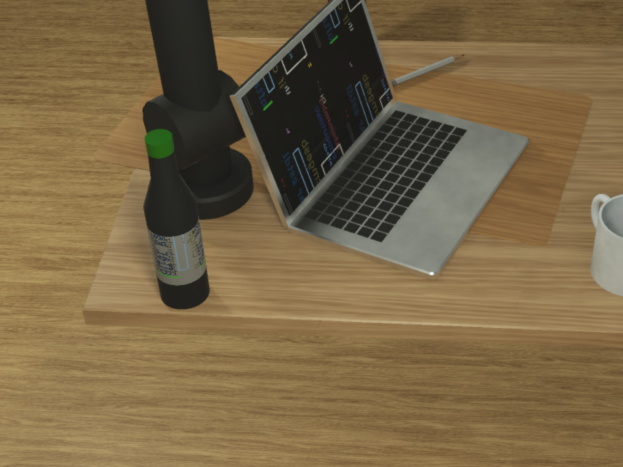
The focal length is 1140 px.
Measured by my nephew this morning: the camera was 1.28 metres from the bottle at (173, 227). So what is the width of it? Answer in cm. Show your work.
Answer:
Distance from the camera = 128.0 cm (your figure)
Edges: (146, 223), (197, 214)
Apparent span = √((197 − 146)² + (223 − 214)²) = 52 px
Real span = distance from the camera × apparent span / focal length = 128.0 × 52 / 1140 = 5.8 cm
